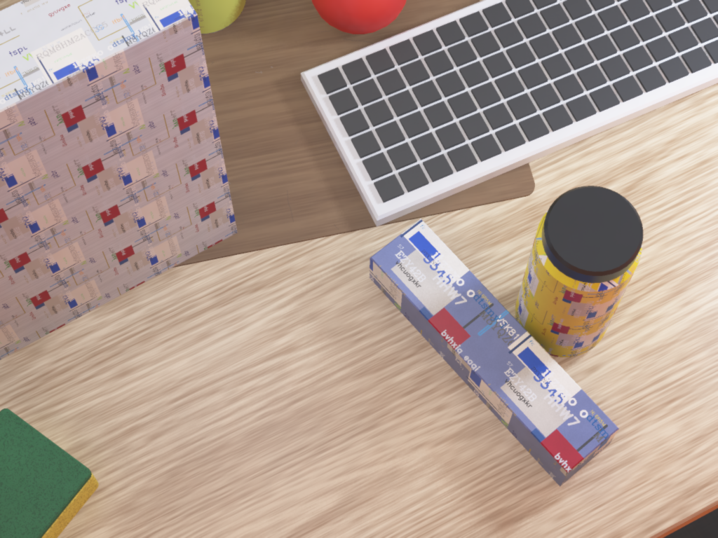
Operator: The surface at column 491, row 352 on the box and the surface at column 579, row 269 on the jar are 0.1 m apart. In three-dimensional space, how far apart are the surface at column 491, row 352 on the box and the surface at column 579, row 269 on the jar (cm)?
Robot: 10 cm
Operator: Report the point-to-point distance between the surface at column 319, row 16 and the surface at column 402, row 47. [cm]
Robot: 6.3 cm
